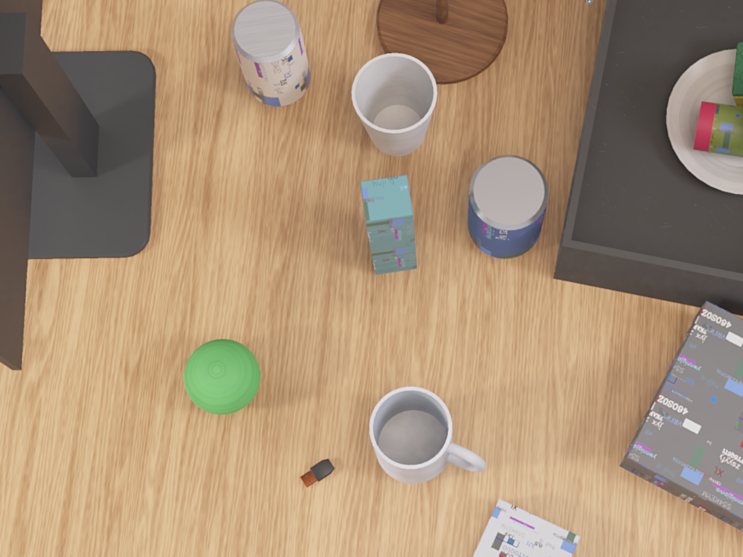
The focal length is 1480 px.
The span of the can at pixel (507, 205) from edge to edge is 7 centimeters.
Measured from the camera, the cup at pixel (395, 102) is 151 centimeters away.
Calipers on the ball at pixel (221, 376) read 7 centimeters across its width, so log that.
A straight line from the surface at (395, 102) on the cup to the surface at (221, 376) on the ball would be 34 centimeters long.
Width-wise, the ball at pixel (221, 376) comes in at 7 centimeters.
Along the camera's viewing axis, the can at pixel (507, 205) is 136 centimeters out.
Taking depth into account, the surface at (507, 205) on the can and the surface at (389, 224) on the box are 12 centimeters apart.
